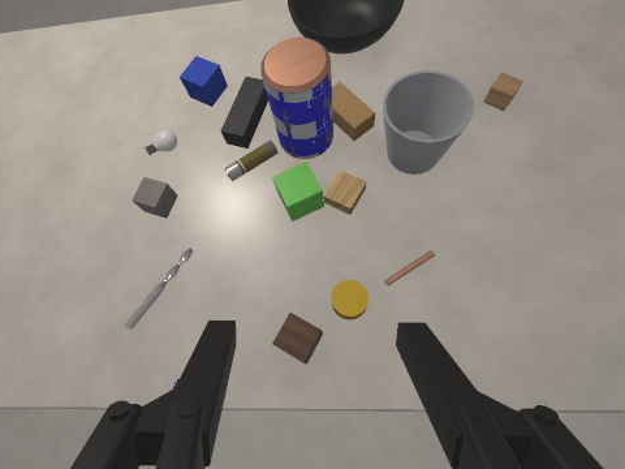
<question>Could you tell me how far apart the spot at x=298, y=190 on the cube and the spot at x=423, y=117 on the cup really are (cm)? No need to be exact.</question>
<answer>about 17 cm</answer>
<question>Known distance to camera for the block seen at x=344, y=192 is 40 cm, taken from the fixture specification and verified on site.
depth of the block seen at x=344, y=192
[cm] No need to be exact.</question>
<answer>40 cm</answer>
